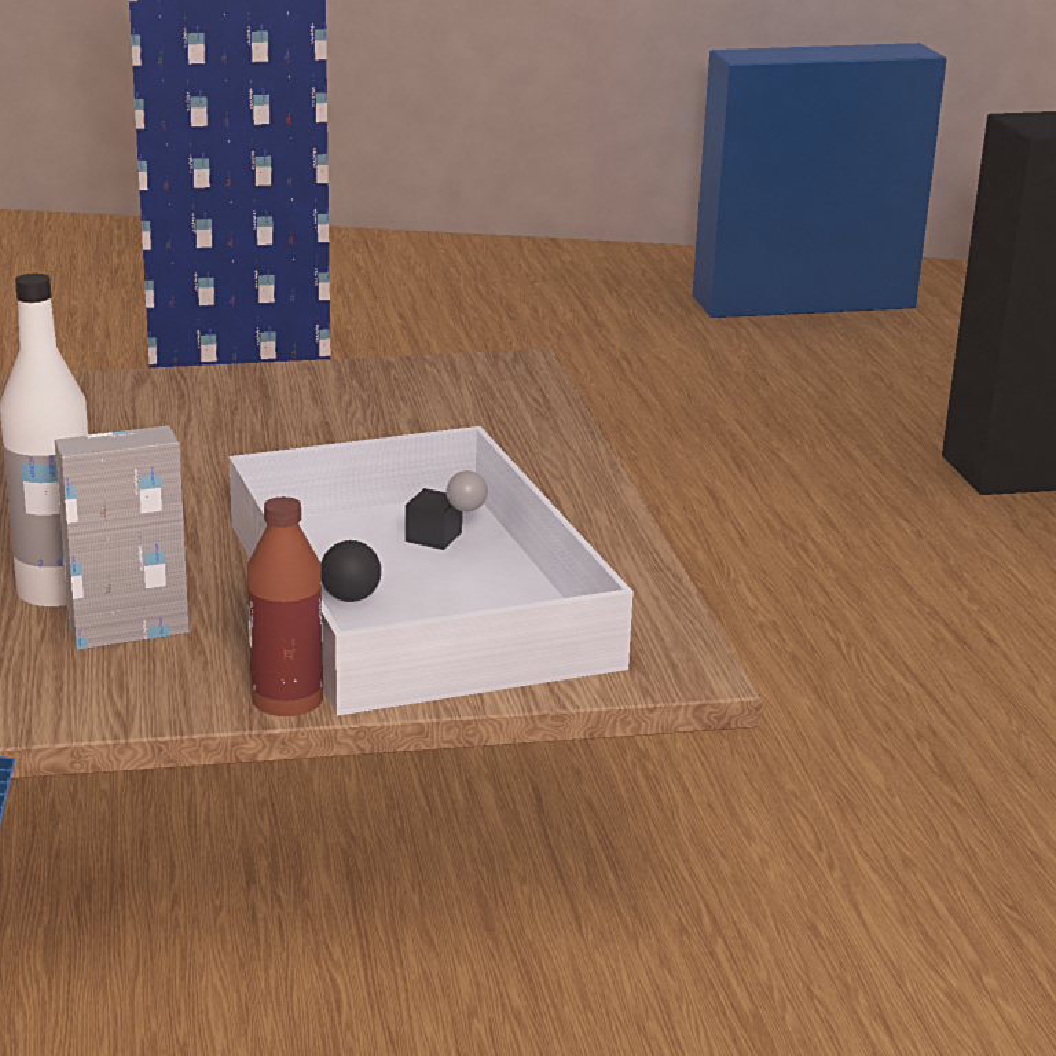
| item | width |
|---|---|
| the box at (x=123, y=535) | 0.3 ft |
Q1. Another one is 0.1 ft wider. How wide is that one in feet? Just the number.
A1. 0.4

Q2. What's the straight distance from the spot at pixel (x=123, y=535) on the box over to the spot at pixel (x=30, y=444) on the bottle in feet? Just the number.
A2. 0.4

